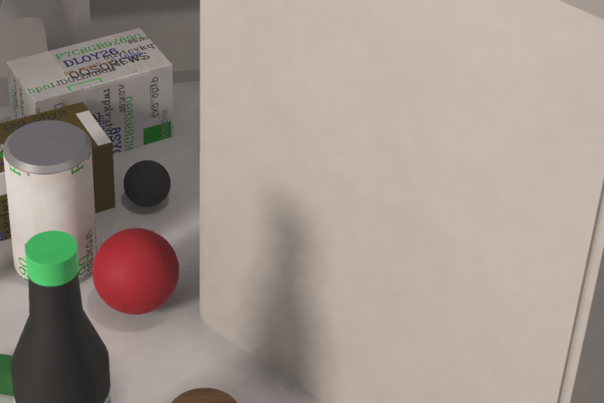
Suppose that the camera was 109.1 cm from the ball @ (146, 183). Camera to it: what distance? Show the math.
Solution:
Distance from the camera = 109.1 cm (given)
No estimate is needed, so the answer is 109.1 cm.
